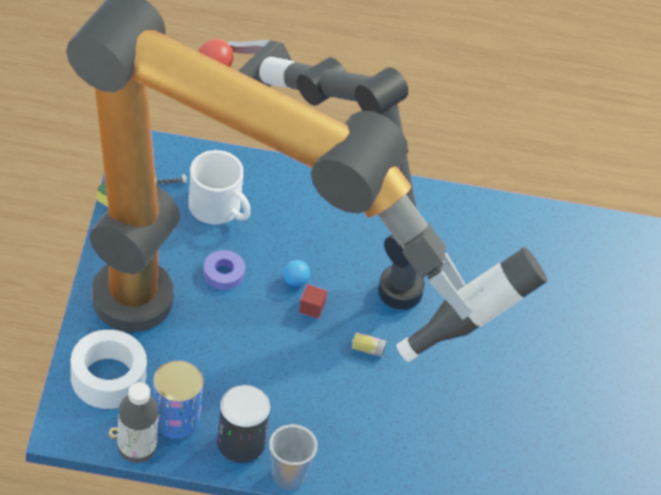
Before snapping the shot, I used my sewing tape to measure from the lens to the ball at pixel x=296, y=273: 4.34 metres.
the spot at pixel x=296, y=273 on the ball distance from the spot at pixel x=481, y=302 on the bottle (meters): 0.63
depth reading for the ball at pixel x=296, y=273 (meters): 4.34
